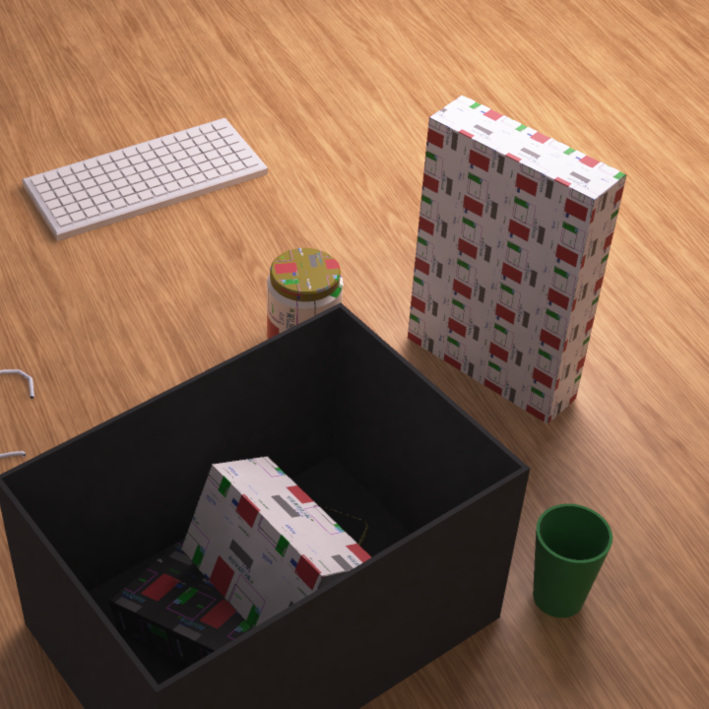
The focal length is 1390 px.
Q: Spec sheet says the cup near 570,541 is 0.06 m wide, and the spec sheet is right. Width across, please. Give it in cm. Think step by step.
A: Physical size = 6.0 cm (as stated)
So the width is 6.0 cm.
